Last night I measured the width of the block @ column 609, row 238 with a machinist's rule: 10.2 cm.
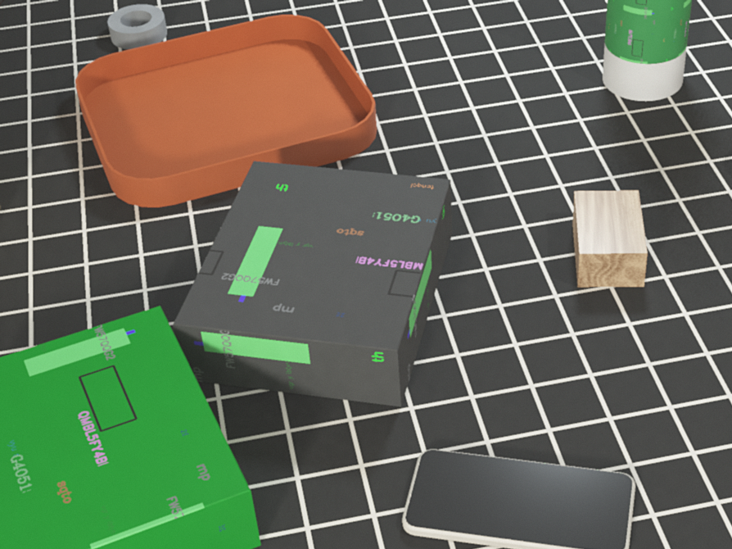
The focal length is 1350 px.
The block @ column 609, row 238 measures 10.2 cm across.
